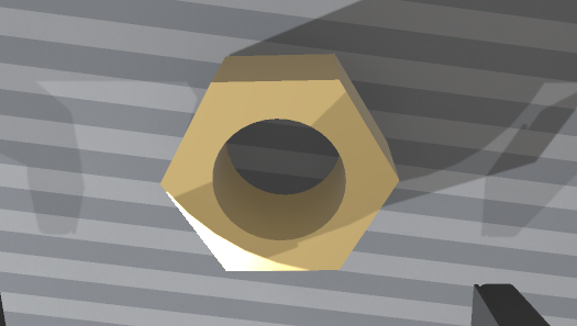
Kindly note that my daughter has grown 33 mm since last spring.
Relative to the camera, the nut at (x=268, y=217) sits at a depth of 105 mm.
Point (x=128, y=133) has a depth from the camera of 110 mm.
